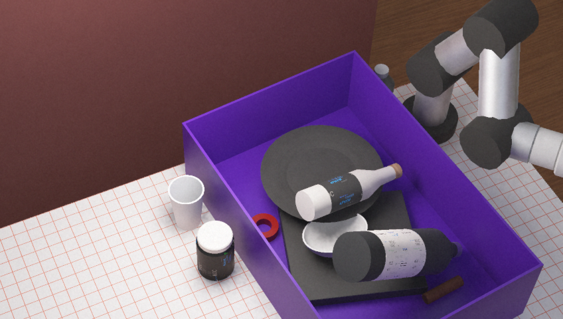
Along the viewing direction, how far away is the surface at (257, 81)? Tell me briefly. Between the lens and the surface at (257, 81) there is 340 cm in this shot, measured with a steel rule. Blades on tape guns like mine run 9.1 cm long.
I'll go with the given 340 cm.
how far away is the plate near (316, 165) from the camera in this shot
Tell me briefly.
The depth is 268 cm.
